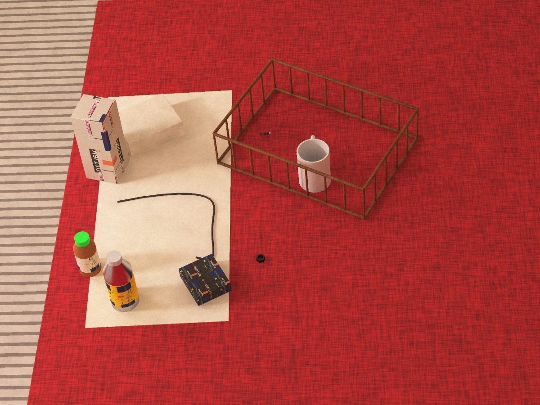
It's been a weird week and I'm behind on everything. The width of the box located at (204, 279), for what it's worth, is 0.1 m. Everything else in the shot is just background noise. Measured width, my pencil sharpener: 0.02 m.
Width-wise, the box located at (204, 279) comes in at 0.1 m.
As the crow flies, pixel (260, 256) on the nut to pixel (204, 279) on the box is 0.17 m.
